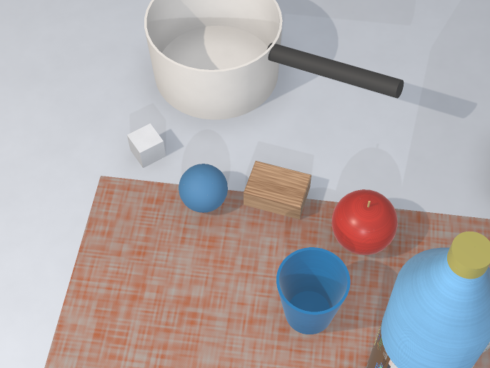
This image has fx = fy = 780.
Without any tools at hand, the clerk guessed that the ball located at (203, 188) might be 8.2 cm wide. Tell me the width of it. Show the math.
Depth ≈ 88.2 cm
Edge pixels: (186, 205), (220, 171)
Apparent span = √((220 - 186)² + (205 - 171)²) = 48 px
True span = depth · apparent span / focal length = 88.2 · 48 / 780 = 5.4 cm
